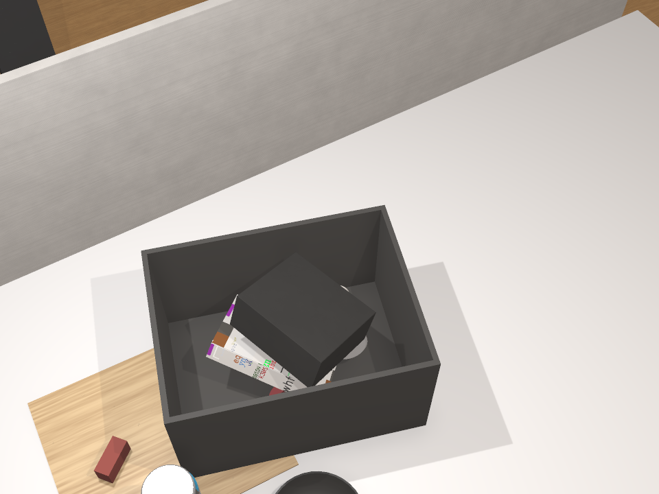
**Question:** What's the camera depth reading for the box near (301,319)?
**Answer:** 1.26 m

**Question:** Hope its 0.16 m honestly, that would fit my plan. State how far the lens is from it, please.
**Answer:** 1.26 m

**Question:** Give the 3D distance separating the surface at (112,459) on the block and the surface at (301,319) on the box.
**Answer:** 0.38 m

